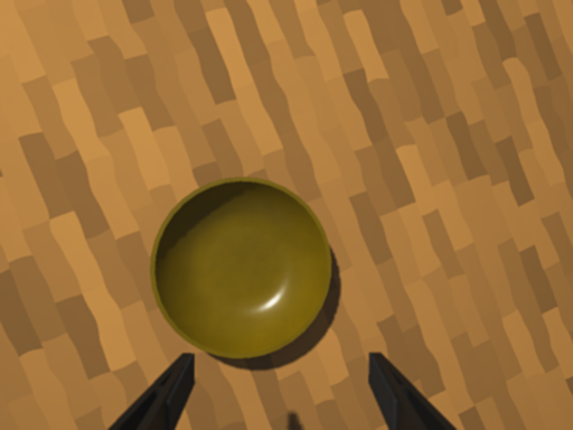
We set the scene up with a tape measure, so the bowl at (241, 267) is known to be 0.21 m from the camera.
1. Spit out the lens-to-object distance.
0.21 m
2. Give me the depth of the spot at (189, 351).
0.207 m
